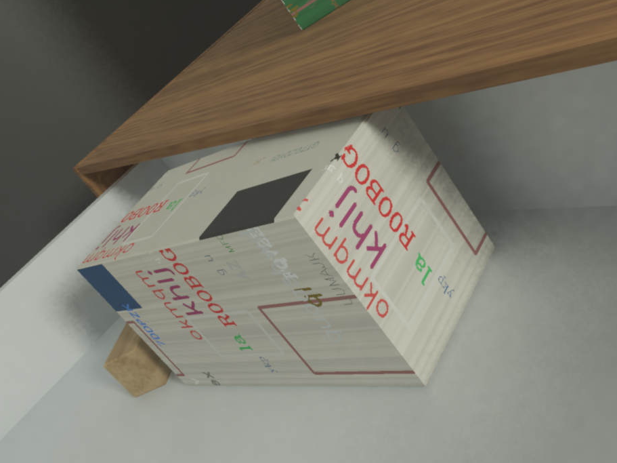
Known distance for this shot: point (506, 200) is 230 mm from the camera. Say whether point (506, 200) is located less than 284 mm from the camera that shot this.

yes

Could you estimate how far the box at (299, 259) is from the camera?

180 mm

